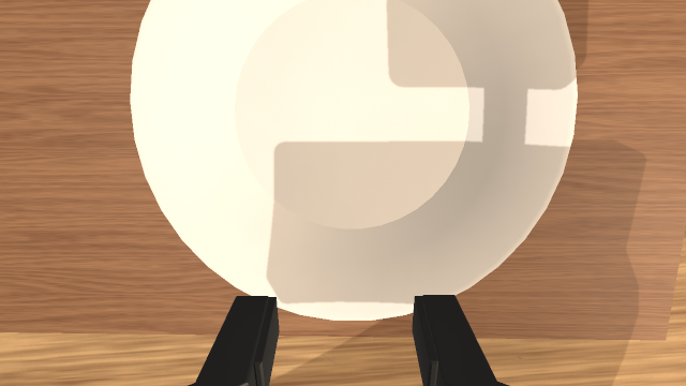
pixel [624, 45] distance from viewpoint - 21.7 cm
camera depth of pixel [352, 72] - 22 cm
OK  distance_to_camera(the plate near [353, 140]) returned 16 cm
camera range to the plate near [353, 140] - 16 cm
